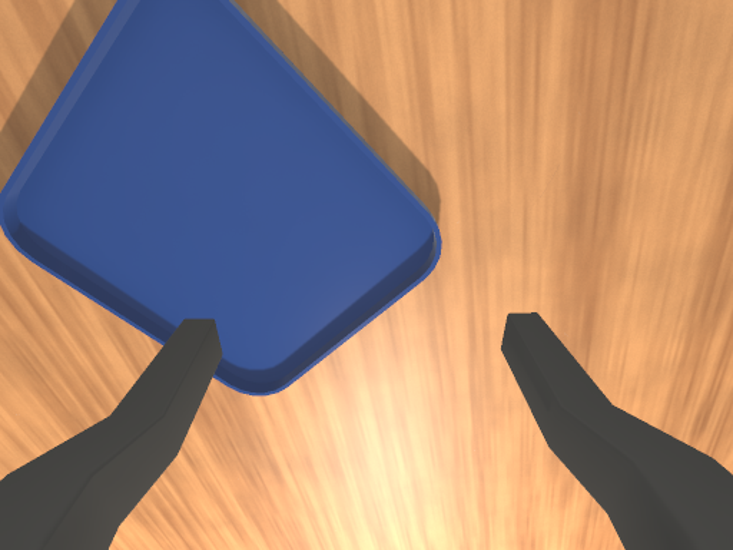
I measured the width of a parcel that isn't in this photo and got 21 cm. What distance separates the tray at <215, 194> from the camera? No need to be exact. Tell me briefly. The camera is separated from the tray at <215, 194> by 18 cm.
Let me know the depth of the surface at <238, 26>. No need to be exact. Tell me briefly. The range from the camera to the surface at <238, 26> is 15 cm.
